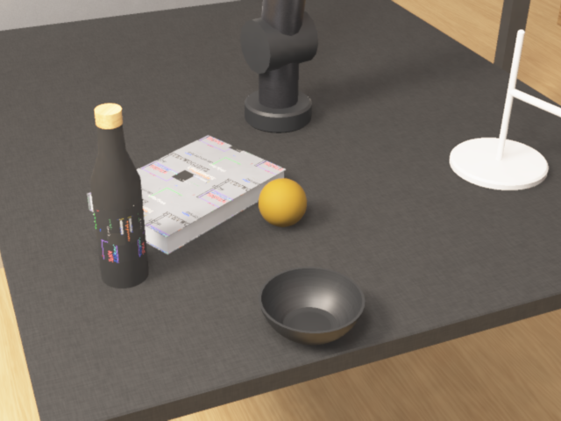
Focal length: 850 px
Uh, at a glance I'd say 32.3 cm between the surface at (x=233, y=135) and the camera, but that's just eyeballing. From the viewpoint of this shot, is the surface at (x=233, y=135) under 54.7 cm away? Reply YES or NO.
NO.

